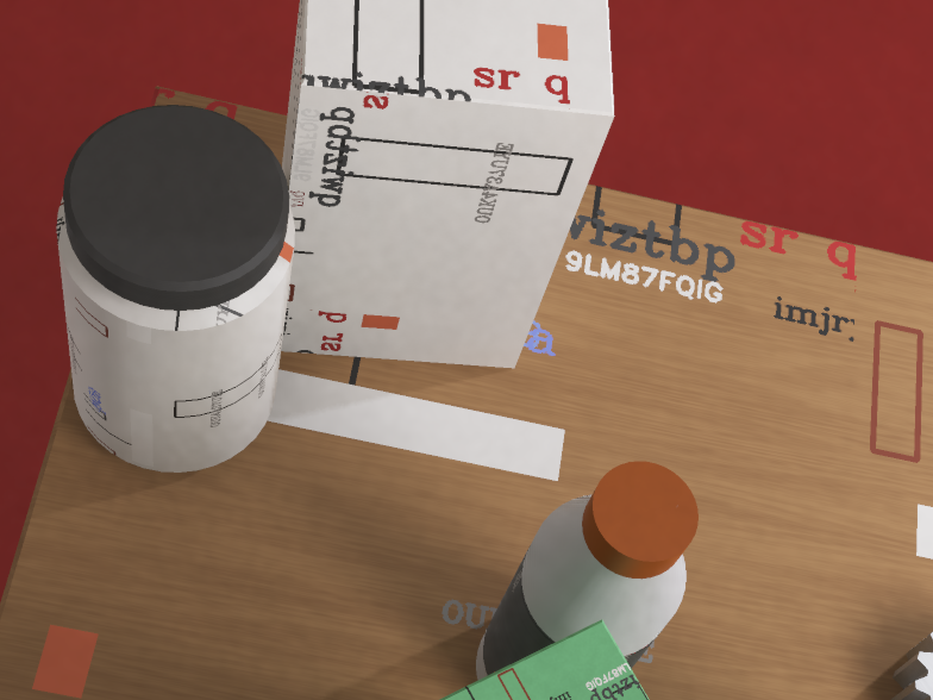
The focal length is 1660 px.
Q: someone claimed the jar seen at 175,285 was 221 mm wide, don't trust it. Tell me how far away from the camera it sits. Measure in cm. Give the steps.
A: Actual size ≈ 6.9 cm
Edges: (65, 300), (289, 276)
Apparent size = sqrt((289 - 65)^2 + (300 - 276)^2) = 225 px
Distance from the camera = focal length * actual size / apparent size = 1660 * 6.9 / 225 = 50.9 cm
